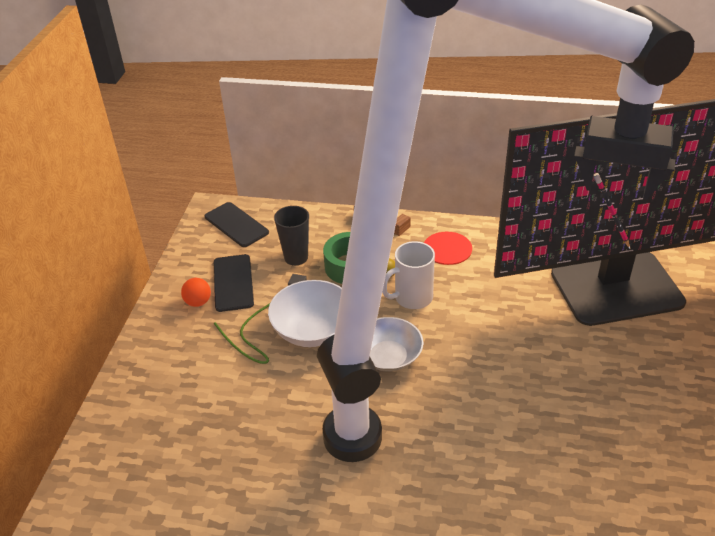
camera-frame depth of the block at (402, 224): 171.2cm.
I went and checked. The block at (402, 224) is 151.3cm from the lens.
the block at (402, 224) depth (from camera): 151.3cm.
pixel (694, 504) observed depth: 109.1cm.
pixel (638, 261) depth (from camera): 143.8cm.
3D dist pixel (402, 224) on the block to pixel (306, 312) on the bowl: 26.9cm.
